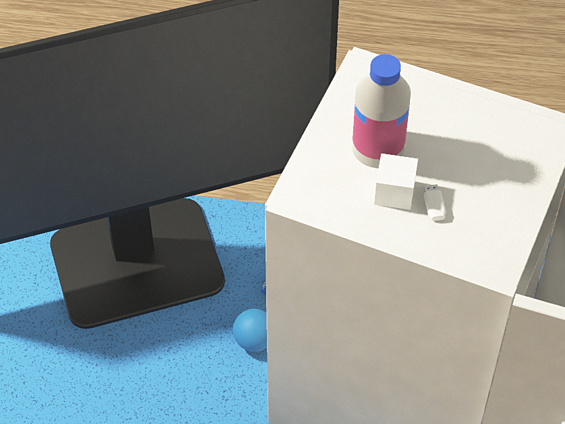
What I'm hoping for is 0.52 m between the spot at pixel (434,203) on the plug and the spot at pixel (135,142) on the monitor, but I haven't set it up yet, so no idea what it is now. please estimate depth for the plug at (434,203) Approximately 1.41 m.
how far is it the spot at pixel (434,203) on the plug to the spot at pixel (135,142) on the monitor Approximately 0.47 m.
